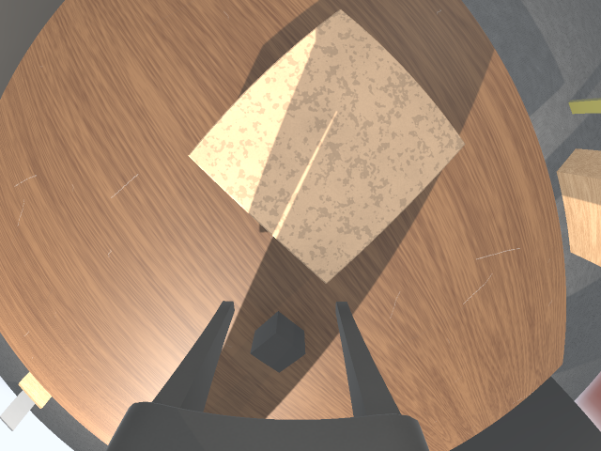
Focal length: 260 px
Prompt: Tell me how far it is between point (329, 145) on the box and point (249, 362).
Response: Approximately 180 mm

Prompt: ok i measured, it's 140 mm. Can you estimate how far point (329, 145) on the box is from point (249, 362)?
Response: 140 mm

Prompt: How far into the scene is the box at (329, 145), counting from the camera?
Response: Approximately 89 mm

